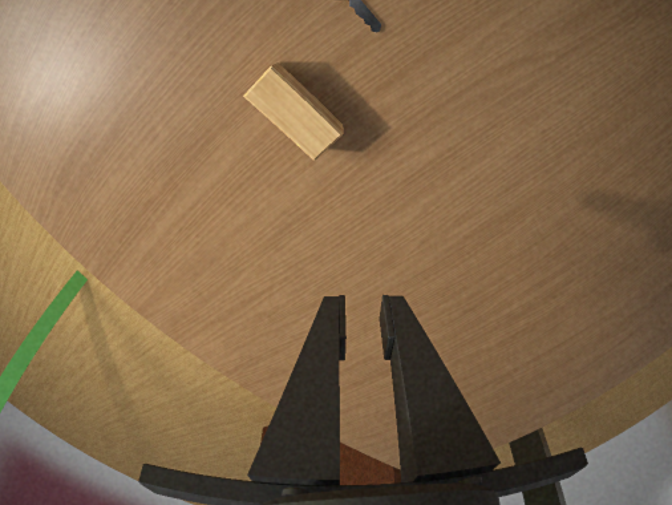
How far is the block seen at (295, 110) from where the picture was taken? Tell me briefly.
Estimated at 7.5 in.
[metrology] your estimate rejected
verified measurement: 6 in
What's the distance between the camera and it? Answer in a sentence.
I'll go with the given 6 in.
